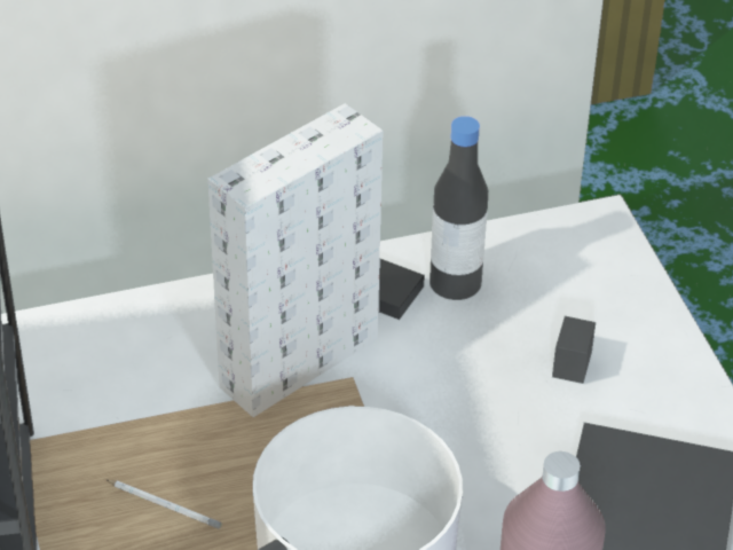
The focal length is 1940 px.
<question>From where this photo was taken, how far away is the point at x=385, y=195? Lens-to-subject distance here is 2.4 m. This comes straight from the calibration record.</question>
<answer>2.4 m.</answer>
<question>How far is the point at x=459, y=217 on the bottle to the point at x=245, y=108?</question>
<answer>0.31 m.</answer>
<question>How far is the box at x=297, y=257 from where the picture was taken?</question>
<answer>1.95 m.</answer>
